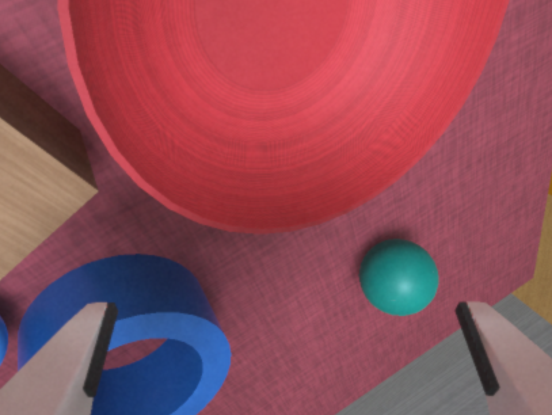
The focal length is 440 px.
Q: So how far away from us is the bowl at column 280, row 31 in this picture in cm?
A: 21.2 centimeters.
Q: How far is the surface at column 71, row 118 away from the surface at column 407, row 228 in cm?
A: 26 centimeters.
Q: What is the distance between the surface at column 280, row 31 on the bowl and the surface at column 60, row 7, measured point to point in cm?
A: 11.1 centimeters.
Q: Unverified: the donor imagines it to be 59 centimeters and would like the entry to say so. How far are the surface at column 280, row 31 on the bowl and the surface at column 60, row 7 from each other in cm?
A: 11.1 centimeters.
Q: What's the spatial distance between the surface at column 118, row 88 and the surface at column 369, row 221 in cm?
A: 21.4 centimeters.
